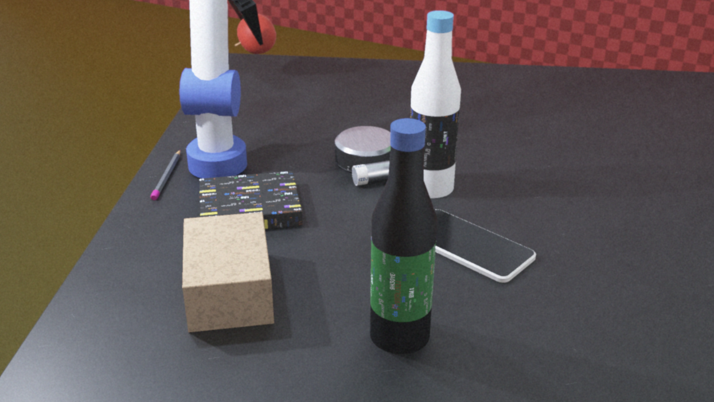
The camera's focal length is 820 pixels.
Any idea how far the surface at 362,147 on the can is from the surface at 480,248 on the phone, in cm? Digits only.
24.2
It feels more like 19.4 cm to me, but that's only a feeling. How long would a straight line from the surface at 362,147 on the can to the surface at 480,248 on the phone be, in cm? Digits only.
24.2
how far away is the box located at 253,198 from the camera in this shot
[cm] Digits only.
100.8
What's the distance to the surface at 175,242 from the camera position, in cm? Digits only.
96.2
